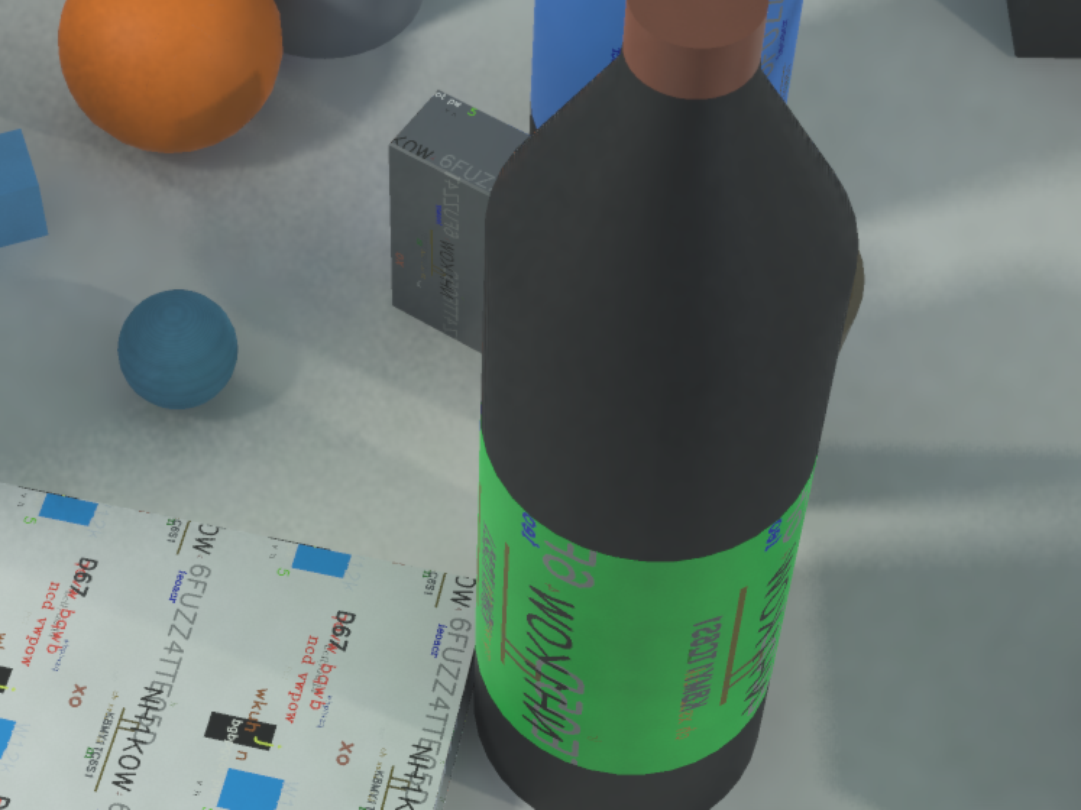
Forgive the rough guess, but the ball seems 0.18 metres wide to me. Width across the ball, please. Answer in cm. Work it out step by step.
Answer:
Distance from the camera: about 82.6 cm
Edges: (117, 349), (236, 349)
Apparent span = 236 - 117 = 119 px
Focal length: about 2520 px
Physical span = distance from the camera * apparent span / focal length = 82.6 * 119 / 2520 = 3.9 cm
